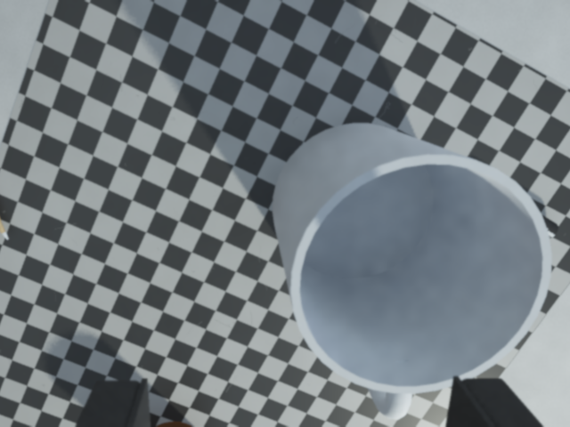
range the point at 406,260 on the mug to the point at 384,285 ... 21 mm
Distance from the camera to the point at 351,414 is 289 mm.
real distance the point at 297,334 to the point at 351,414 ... 67 mm
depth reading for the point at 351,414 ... 289 mm
